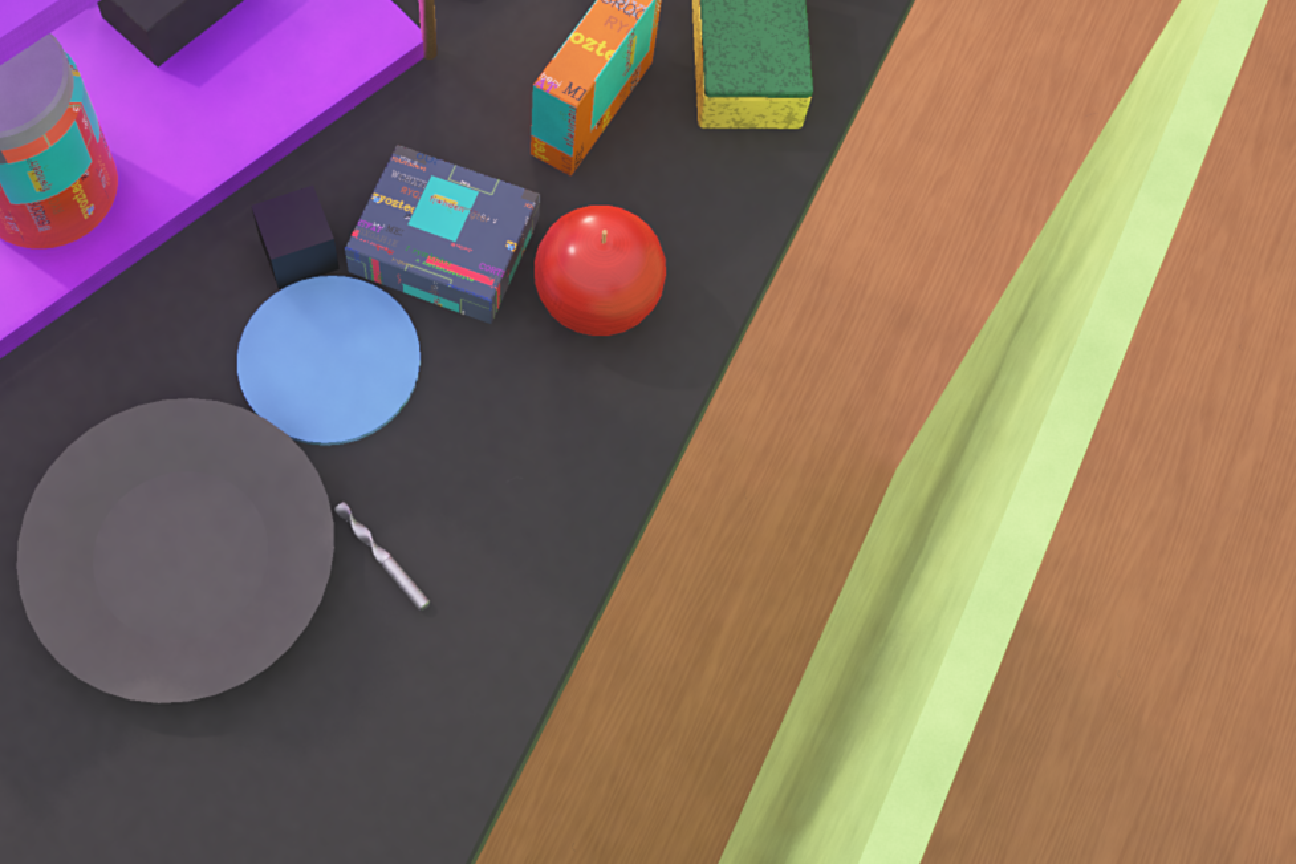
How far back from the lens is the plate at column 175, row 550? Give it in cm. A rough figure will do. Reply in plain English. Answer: Measured from the camera, the plate at column 175, row 550 is 85cm away.
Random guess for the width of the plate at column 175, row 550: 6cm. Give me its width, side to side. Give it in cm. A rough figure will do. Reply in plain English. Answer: The width of the plate at column 175, row 550 is 16cm.
